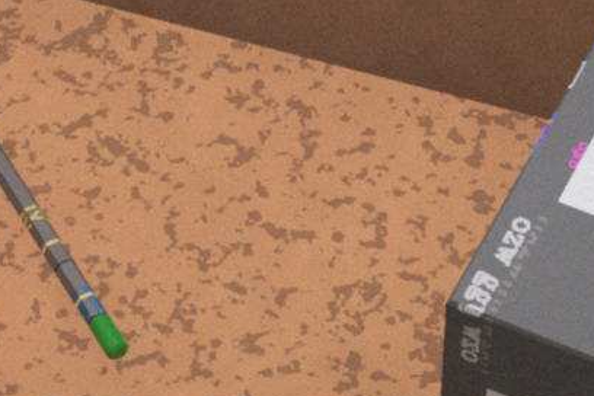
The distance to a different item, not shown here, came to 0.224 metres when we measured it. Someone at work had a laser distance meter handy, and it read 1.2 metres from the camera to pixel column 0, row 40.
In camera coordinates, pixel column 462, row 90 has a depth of 1.176 metres.
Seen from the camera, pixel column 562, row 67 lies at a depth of 1.144 metres.
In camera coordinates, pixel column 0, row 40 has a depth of 1.2 metres.
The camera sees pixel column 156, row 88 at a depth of 1.184 metres.
